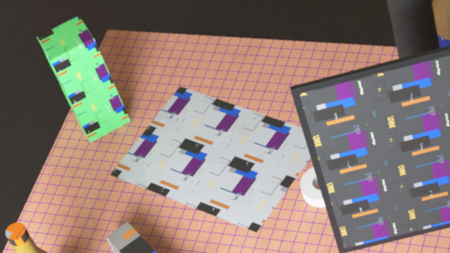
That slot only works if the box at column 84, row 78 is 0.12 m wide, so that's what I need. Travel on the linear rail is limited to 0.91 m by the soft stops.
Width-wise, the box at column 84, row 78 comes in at 0.08 m.
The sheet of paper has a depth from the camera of 2.3 m.
